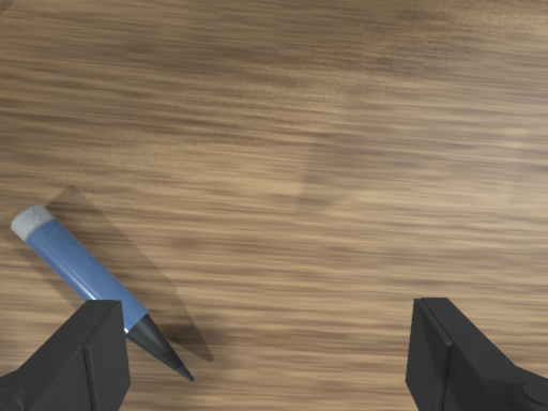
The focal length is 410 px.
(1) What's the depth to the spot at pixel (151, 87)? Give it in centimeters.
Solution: 16.2 centimetres
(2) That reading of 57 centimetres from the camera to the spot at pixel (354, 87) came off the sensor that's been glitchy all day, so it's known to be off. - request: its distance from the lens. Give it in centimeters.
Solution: 16.7 centimetres
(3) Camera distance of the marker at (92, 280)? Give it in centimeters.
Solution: 14.3 centimetres
